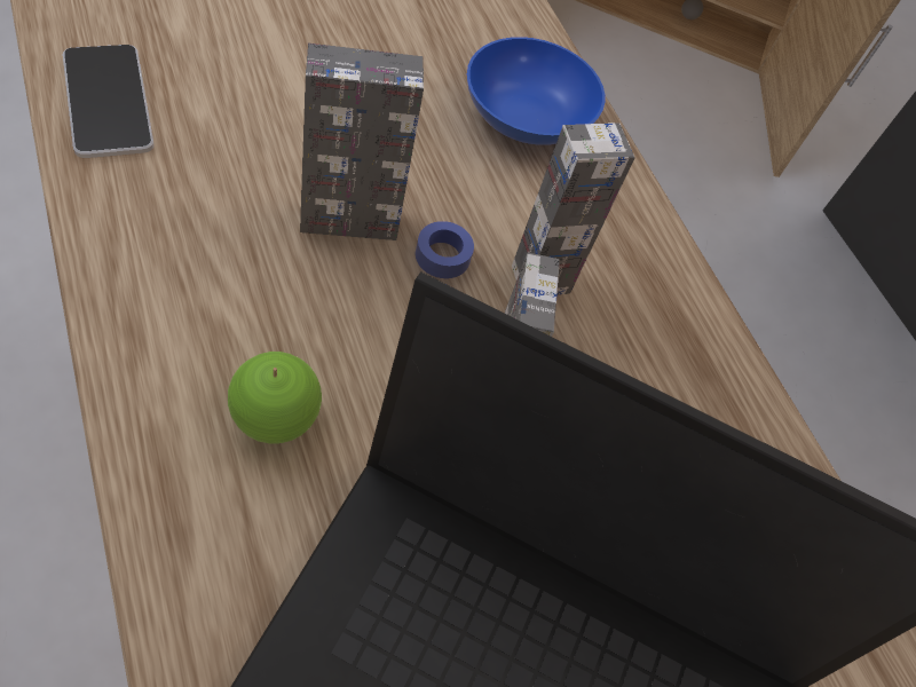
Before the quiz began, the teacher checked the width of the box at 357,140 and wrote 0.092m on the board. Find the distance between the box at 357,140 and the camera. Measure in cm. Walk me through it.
True span = 9.2 cm, as given
Opposite edges: (303, 137), (412, 146)
Span in the image = √((412 - 303)² + (146 - 137)²) = 109 px
Focal length ≈ 870 px
Distance from the camera = focal length × true span / span in the image = 870 × 9.2 / 109 = 73.4 cm
